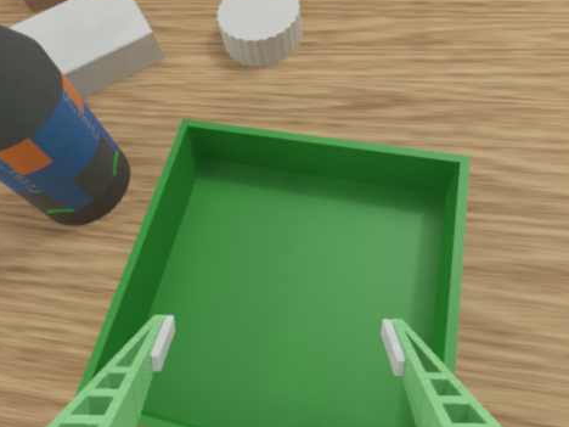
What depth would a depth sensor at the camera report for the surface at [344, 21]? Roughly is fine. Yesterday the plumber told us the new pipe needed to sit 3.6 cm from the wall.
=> 27 cm.
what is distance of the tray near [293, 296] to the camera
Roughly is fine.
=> 21 cm.
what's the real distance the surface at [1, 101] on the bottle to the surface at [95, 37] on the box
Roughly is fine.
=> 12 cm.
